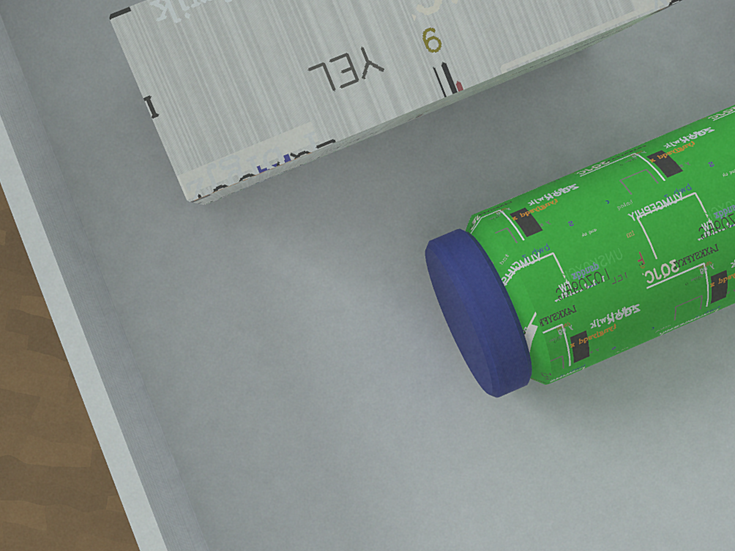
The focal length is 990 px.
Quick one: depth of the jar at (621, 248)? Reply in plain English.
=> The depth of the jar at (621, 248) is 328 mm.
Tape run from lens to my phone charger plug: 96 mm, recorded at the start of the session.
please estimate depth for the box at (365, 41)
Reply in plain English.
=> The box at (365, 41) has a depth from the camera of 310 mm.
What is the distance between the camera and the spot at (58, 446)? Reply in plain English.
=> The depth of the spot at (58, 446) is 382 mm.
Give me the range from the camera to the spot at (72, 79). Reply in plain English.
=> The camera sees the spot at (72, 79) at a depth of 403 mm.
